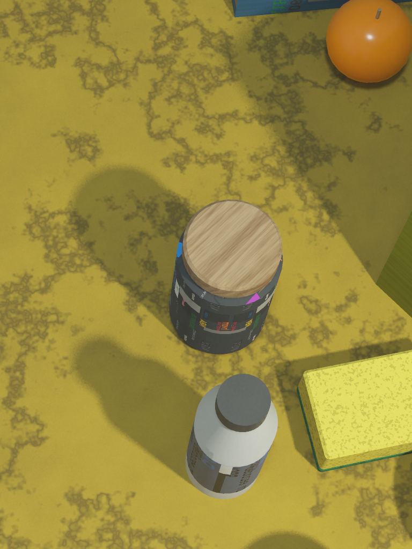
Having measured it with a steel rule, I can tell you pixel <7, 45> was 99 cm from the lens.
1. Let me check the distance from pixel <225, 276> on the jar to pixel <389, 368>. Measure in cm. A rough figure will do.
13 cm
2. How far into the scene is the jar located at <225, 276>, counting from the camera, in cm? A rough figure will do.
82 cm
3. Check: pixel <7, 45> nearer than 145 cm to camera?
Yep
